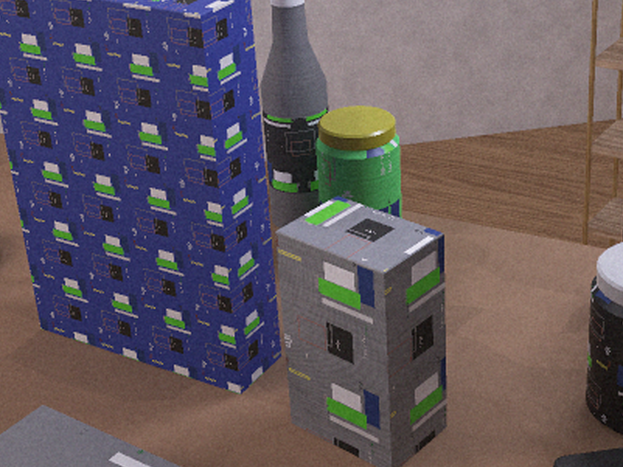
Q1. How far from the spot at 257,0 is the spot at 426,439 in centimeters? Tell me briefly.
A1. I get 245.2cm.

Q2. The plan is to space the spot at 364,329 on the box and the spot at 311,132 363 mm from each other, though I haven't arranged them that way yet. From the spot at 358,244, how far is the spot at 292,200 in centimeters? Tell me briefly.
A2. About 33.9cm apart.

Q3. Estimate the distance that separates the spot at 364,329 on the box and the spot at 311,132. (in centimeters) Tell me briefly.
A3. It's about 33.9cm.

